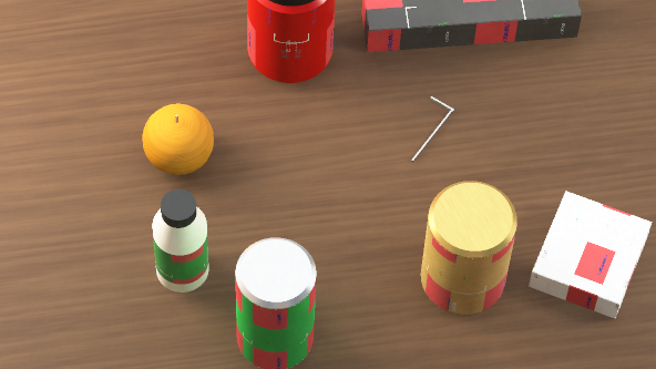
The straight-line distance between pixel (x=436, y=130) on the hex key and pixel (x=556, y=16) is 0.5 ft.
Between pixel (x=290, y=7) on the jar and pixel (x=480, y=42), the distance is 0.7 ft.
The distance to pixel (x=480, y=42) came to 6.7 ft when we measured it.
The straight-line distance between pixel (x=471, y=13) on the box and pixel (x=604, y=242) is 0.8 ft.
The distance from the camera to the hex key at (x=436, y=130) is 6.5 ft.
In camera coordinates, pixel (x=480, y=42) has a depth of 6.7 ft.
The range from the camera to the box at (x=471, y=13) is 6.6 ft.
